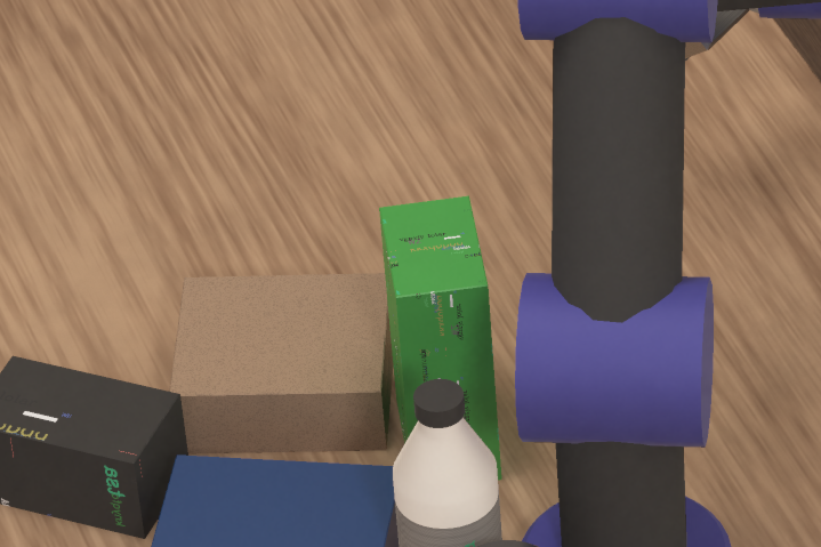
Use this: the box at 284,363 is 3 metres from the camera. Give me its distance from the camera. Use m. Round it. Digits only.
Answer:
3
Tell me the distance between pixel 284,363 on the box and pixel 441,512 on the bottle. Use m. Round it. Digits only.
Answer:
0.3
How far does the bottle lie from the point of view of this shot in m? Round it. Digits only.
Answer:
2.8
